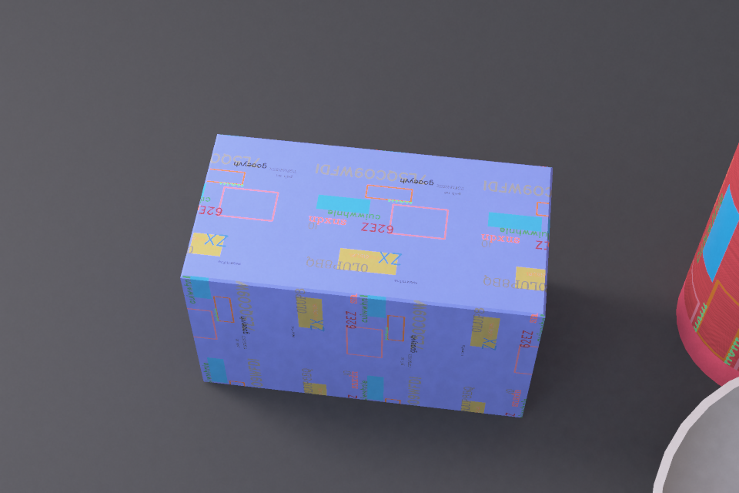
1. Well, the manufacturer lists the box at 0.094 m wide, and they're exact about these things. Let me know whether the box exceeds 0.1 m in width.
nope
